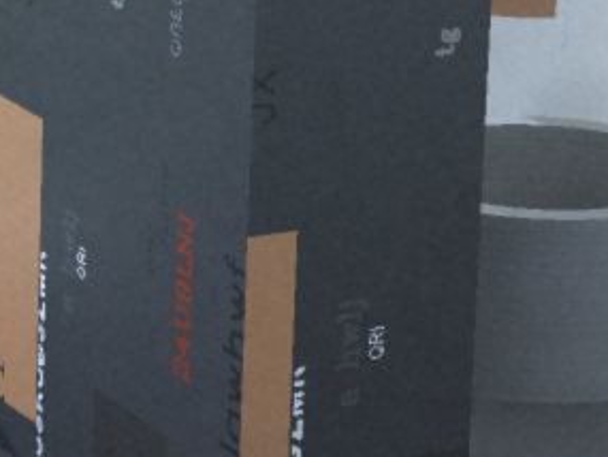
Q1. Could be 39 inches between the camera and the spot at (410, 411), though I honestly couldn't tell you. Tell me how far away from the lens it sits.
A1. 43.2 inches

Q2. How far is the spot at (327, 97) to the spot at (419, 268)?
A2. 1.9 inches

